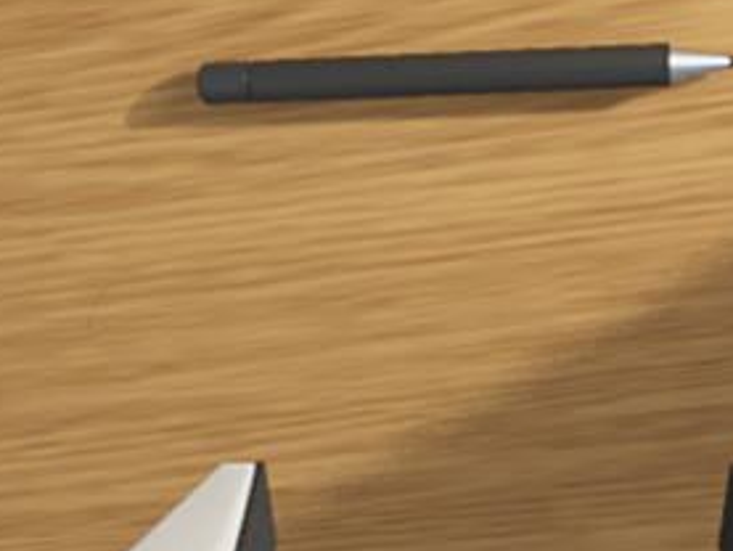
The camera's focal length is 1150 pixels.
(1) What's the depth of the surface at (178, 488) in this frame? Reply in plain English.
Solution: The surface at (178, 488) sits about 27.2 cm away.
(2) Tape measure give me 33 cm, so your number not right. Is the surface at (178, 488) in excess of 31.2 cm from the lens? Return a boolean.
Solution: true
